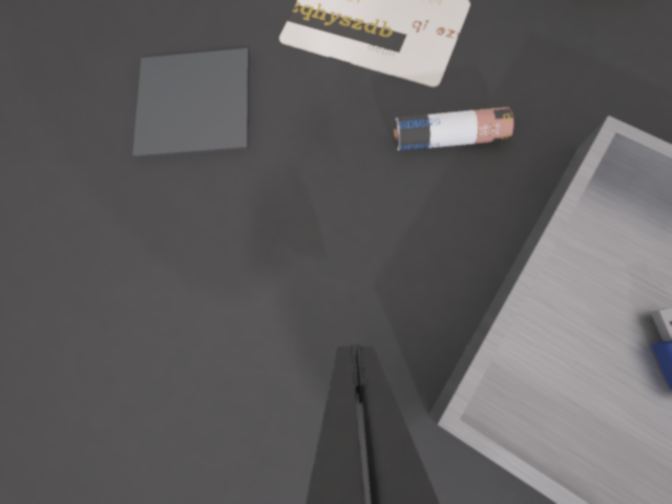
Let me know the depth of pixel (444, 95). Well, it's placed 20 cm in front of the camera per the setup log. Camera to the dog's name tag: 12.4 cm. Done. 20 cm
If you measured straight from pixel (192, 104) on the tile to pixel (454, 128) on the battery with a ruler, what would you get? 12.2 cm
